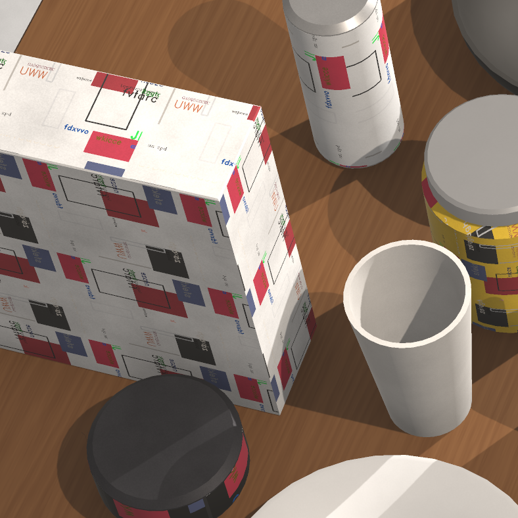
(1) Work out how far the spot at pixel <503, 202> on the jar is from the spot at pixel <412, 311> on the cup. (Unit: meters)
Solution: 0.09 m
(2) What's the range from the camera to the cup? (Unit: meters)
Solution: 1.75 m
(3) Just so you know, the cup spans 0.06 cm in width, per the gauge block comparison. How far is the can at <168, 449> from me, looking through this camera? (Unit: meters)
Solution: 1.74 m
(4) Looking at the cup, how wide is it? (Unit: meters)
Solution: 0.06 cm can't be right. It looks like about 0.06 m.
